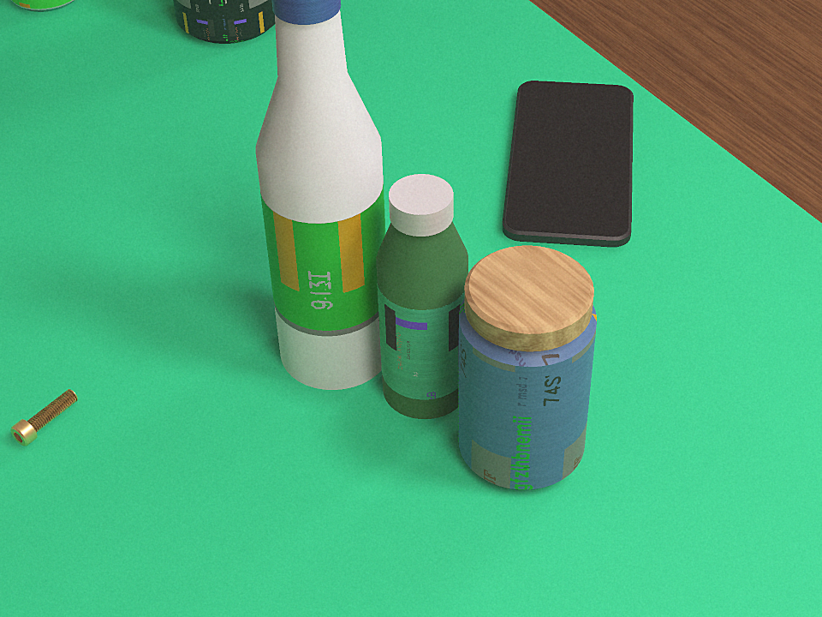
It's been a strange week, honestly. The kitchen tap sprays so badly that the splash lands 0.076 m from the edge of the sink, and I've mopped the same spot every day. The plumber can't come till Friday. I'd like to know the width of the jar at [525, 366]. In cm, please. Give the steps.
Distance from the camera ≈ 64.8 cm
Edge pixels: (459, 367), (592, 368)
Span in the image = sqrt((592 - 459)^2 + (368 - 367)^2) = 133 px
Focal length ≈ 1400 px
True span = distance from the camera * span in the image / focal length = 64.8 * 133 / 1400 = 6.2 cm
